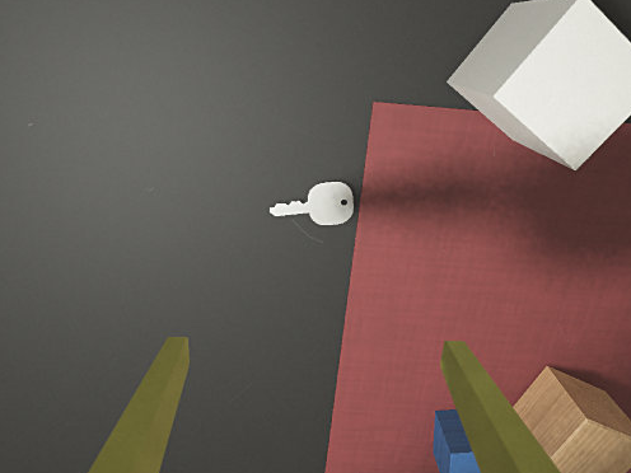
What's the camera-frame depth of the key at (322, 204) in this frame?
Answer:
28.9 centimeters
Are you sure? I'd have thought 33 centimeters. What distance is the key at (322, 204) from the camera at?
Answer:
28.9 centimeters
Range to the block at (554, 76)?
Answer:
19.9 centimeters
